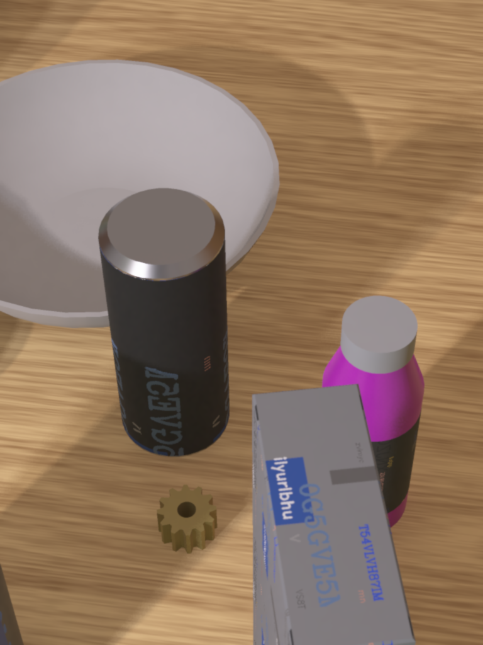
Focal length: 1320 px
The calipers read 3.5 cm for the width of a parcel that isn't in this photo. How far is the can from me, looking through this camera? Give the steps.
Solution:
True size ~ 5.2 cm
Opposite edges: (109, 324), (227, 320)
Size in the image = sqrt((227 - 109)**2 + (324 - 320)**2) = 118 px
Depth = focal length * true size / size in the image = 1320 * 5.2 / 118 = 58.2 cm
